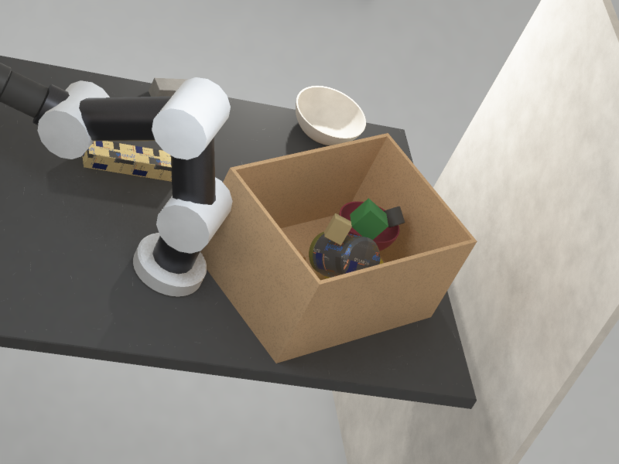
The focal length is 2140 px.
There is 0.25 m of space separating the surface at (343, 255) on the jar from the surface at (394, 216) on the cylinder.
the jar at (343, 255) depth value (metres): 5.53
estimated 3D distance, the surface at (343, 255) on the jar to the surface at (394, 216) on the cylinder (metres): 0.25
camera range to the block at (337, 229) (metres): 5.52
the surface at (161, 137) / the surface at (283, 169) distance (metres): 0.49
